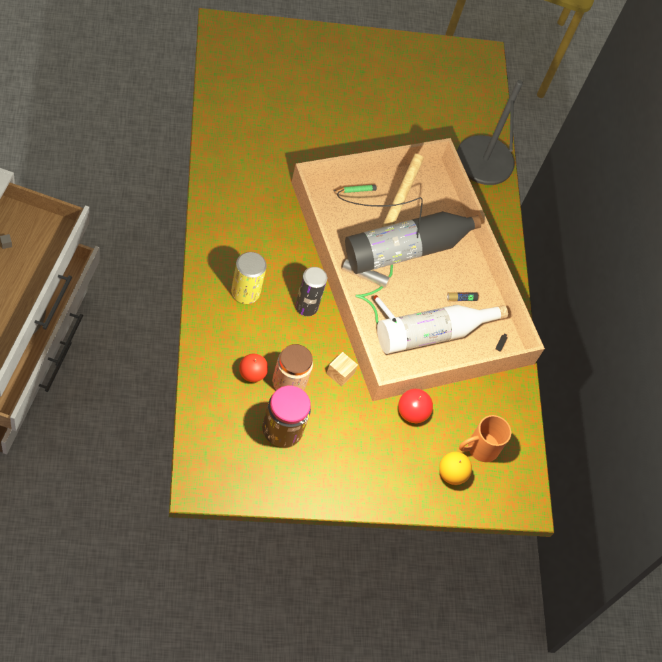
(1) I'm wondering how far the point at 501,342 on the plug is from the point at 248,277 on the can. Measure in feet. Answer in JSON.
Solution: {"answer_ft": 2}
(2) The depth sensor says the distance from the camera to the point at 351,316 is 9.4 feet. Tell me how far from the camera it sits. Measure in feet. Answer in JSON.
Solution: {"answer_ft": 9.4}
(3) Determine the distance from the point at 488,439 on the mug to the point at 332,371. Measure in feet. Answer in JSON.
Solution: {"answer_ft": 1.3}
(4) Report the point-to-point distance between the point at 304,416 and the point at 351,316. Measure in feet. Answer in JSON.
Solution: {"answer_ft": 1.1}
